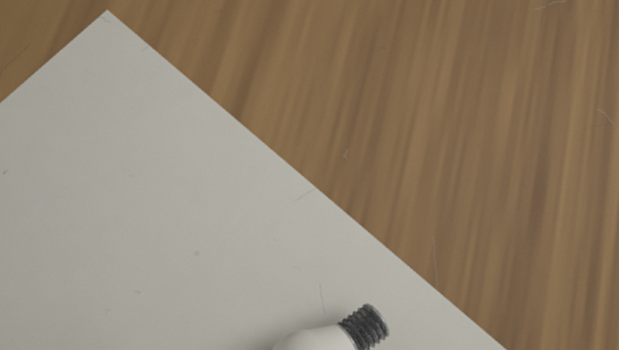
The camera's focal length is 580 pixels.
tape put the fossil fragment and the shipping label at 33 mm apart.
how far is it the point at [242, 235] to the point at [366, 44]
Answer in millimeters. ~82mm
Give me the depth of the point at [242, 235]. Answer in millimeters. ~179mm
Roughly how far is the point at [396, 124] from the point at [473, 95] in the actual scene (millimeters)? ~34mm
